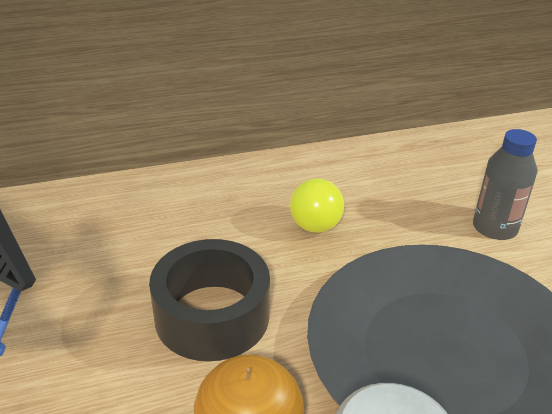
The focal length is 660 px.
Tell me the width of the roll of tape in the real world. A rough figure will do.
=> 4 inches
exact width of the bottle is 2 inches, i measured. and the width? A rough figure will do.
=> 2 inches
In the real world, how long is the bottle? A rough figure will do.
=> 5 inches
